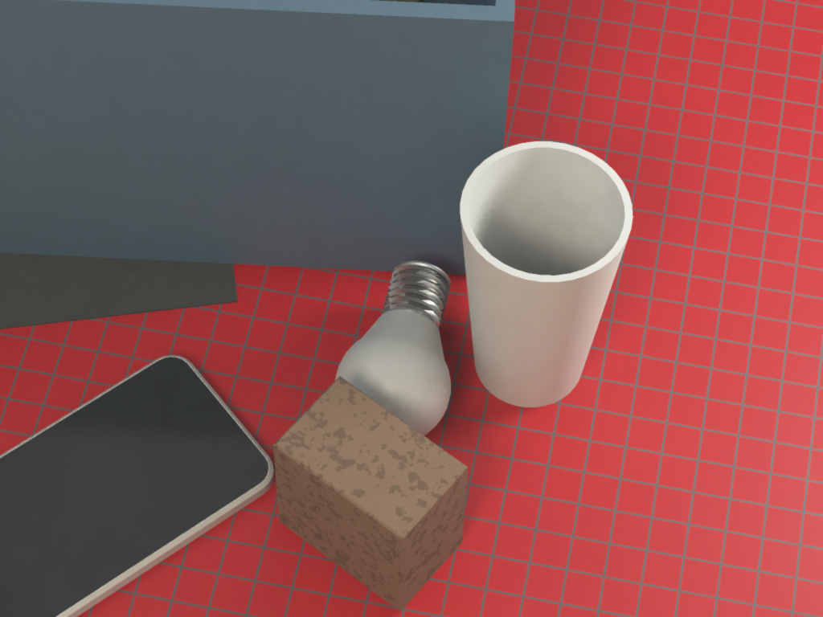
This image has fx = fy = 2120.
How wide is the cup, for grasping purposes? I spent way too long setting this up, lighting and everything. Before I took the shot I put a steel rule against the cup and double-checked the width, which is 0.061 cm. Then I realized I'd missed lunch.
It looks closer to 0.061 m, so I'd double-check that 0.061 cm.

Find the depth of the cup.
0.869 m.

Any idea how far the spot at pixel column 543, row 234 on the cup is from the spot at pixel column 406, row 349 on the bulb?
0.075 m.

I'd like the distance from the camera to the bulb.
0.852 m.

